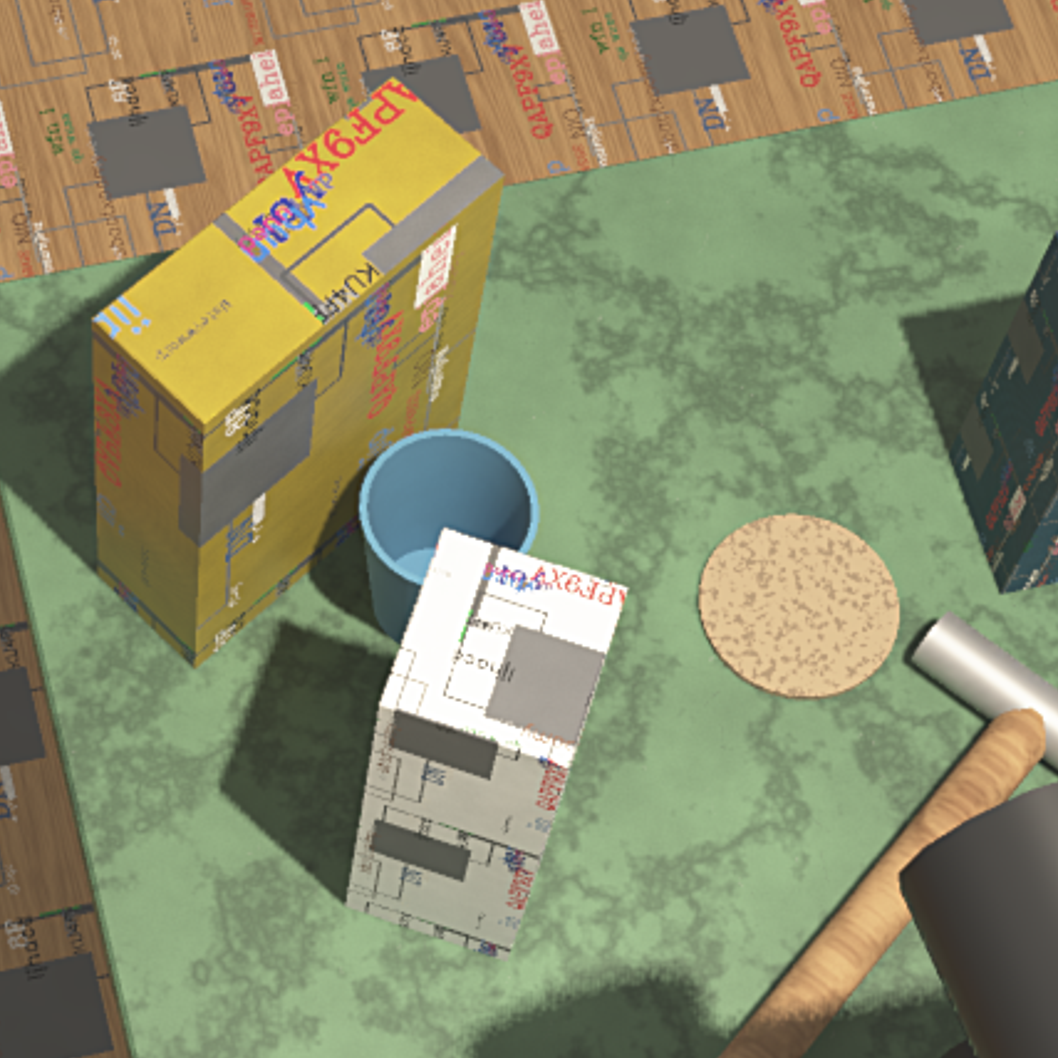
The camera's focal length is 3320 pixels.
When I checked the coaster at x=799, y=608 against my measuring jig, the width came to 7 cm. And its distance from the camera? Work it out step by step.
Real size ≈ 7.0 cm (your figure)
Edge pixels: (699, 608), (898, 608)
Apparent size = 898 - 699 = 199 px
Distance = focal length * real size / apparent size = 3320 * 7.0 / 199 = 116.8 cm
